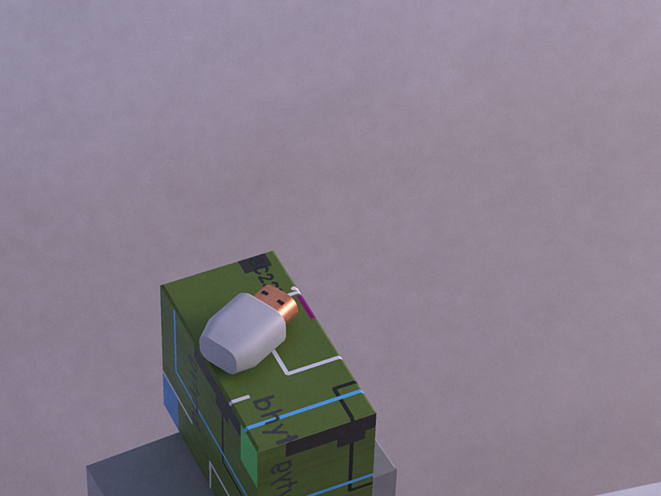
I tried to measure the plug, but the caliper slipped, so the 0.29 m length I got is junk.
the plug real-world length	0.03 m.
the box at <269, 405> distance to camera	0.68 m.
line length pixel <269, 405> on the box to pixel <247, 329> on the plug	0.02 m.
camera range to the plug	0.69 m.
